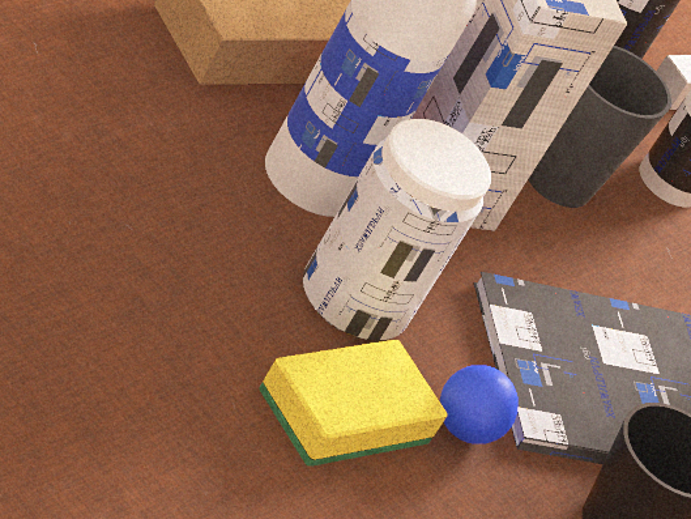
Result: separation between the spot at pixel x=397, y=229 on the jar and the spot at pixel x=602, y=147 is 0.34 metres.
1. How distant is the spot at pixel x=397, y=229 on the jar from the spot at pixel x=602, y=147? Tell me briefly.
Straight line: 0.34 metres.
